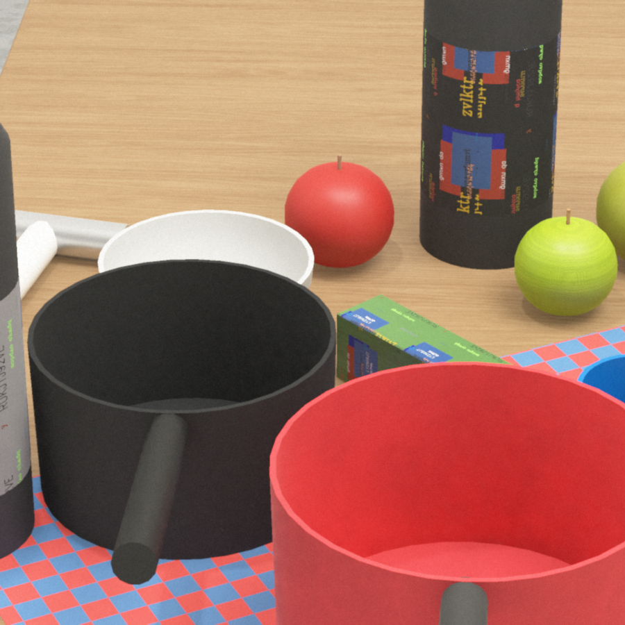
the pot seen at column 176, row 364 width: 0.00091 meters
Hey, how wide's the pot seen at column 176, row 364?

It looks closer to 0.15 meters, so I'd double-check that 0.00091 meters.

